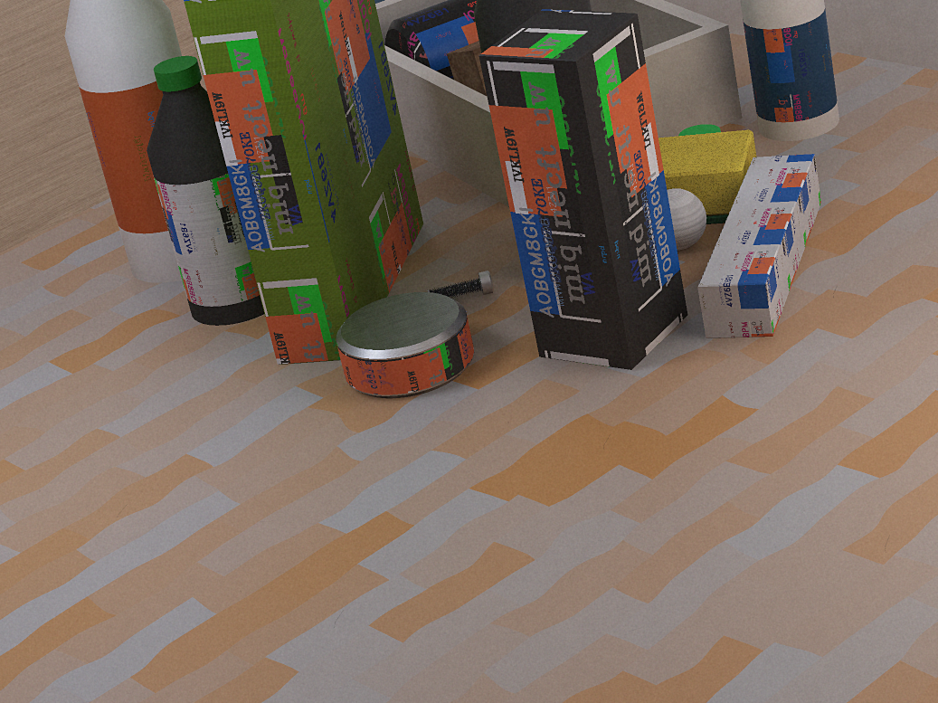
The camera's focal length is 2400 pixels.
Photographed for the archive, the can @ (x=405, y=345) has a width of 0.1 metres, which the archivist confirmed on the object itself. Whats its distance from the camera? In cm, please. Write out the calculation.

True size = 10.0 cm (from the question)
Opposite edges: (341, 359), (470, 331)
Apparent size = sqrt((470 - 341)^2 + (359 - 331)^2) = 132 px
Distance from the camera = focal length * true size / apparent size = 2400 * 10.0 / 132 = 181.8 cm
